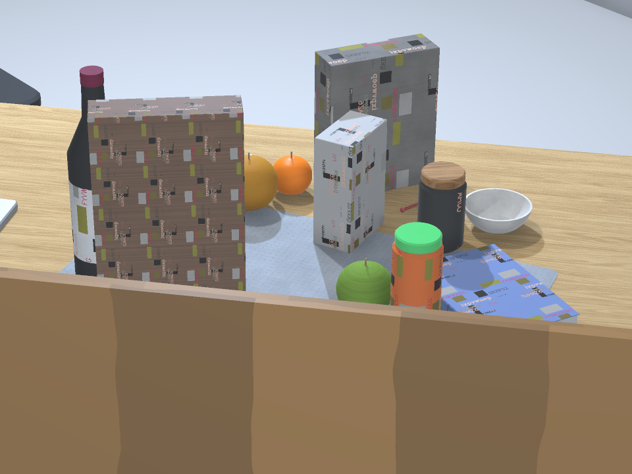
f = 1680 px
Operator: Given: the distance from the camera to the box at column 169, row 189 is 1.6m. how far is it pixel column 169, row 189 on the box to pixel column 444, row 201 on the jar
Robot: around 0.3m
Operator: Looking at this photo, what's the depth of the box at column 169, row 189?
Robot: 1.6m
